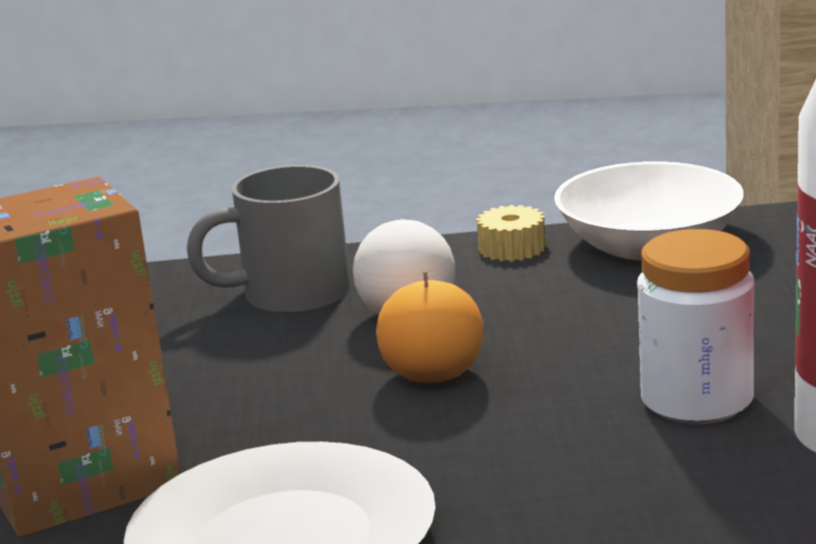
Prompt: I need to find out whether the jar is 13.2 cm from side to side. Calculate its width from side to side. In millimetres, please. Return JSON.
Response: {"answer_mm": 64}

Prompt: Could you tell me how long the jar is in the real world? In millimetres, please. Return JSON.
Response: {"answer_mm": 112}

